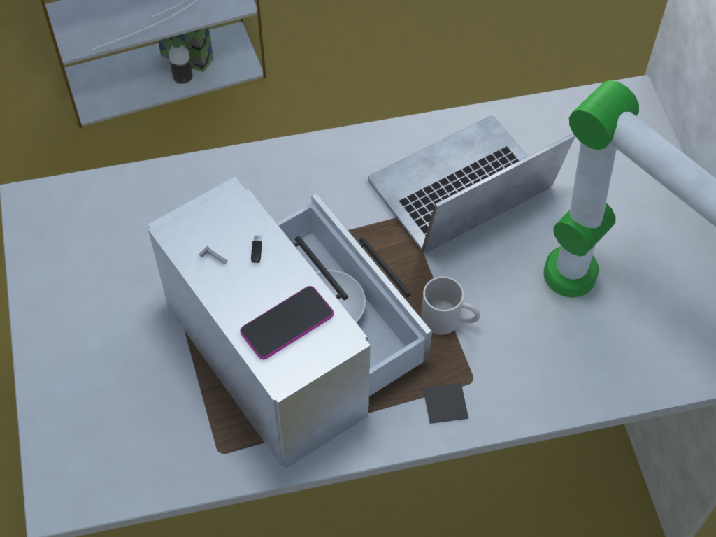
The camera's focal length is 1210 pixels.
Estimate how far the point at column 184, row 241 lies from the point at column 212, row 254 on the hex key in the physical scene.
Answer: about 6 centimetres
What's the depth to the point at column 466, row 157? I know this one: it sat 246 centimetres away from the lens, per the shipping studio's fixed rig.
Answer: 246 centimetres
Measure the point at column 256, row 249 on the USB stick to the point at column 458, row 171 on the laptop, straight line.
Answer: about 58 centimetres
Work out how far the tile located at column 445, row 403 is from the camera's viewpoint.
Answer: about 218 centimetres
